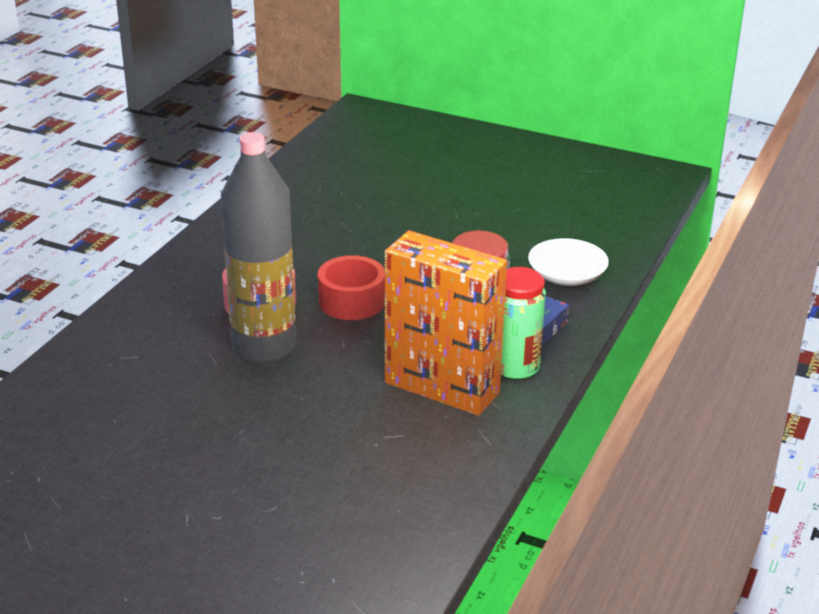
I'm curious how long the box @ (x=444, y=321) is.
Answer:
0.21 m
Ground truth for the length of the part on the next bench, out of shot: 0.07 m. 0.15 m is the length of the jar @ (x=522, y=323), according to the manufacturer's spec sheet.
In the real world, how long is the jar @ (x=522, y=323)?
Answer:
0.15 m
